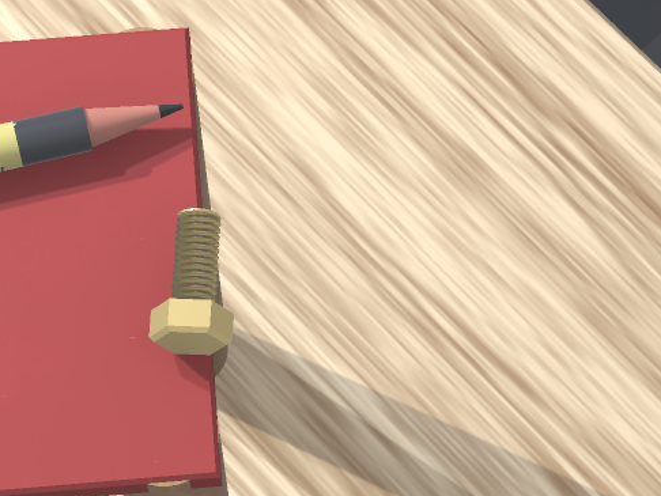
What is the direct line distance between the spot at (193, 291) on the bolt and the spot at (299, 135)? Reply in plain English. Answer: I get 0.229 m.
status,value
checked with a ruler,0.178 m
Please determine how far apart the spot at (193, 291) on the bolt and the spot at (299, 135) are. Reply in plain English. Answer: 0.178 m
